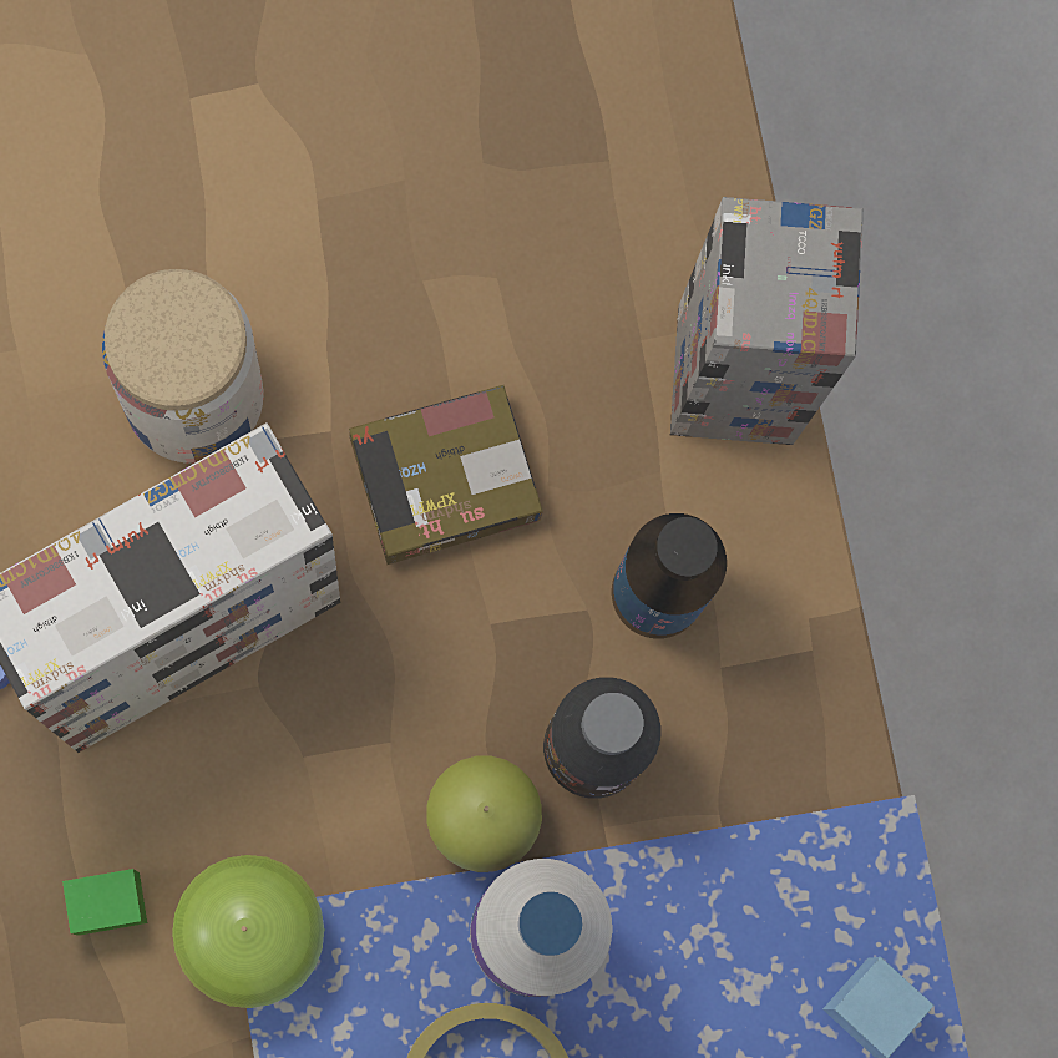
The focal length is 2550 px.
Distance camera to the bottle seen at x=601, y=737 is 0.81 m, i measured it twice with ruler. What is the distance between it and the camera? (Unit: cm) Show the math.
Depth ≈ 81.0 cm (your figure)
So the depth is 81.0 cm.
